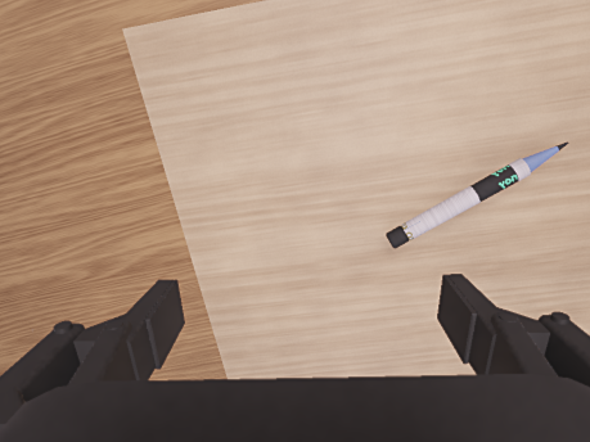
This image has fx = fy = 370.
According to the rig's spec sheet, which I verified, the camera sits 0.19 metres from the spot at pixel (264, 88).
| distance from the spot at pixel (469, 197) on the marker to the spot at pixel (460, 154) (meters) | 0.023 |
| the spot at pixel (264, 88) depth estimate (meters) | 0.19 |
